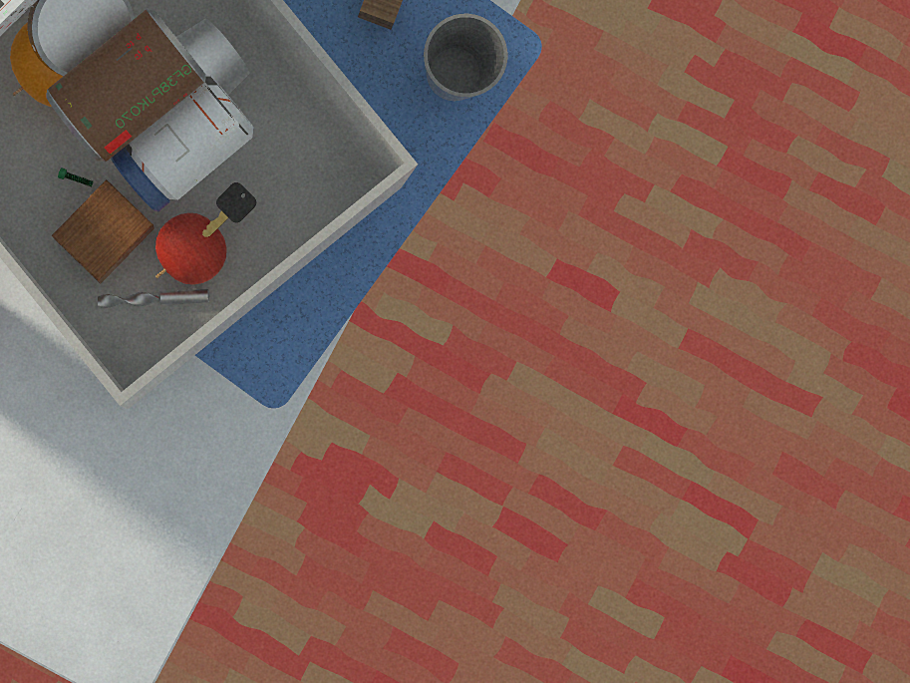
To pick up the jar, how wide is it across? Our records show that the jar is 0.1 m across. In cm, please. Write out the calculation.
Real size = 10.0 cm (from the question)
Answer: 10.0 cm
